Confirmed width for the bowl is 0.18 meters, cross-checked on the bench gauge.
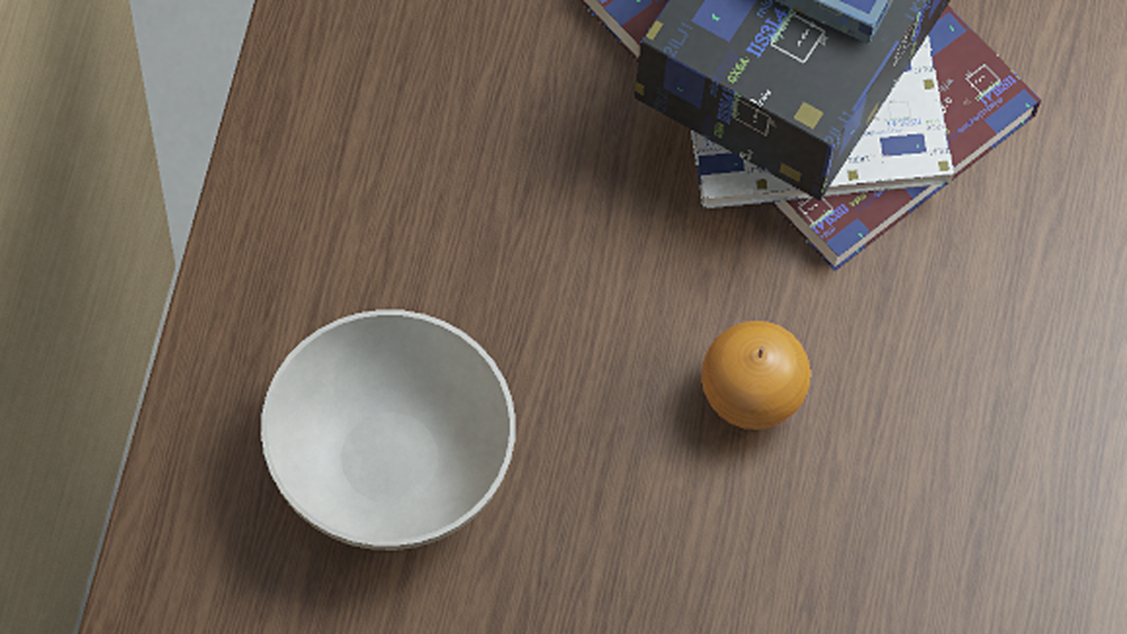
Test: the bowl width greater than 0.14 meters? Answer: Yep.
